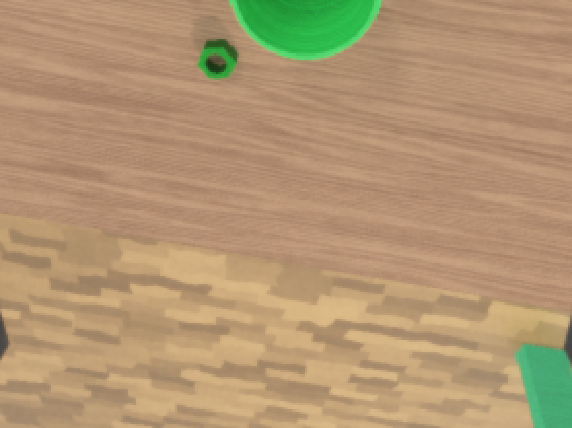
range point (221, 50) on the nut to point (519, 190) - 10.9 inches
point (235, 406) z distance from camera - 97 inches
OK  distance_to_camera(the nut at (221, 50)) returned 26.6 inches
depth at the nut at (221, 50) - 26.6 inches
